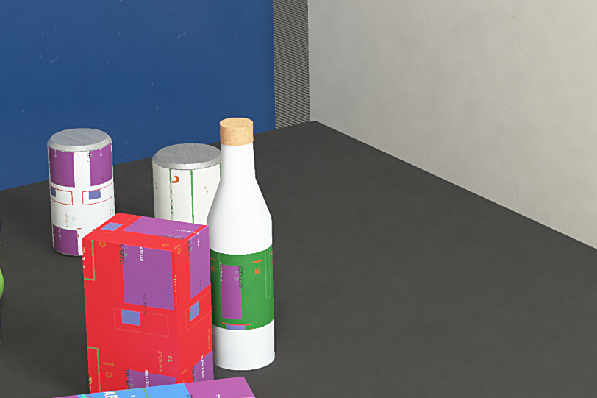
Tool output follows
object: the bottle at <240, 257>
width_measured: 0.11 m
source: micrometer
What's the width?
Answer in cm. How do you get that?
Real size: about 11.0 cm (as stated)
Answer: 11.0 cm
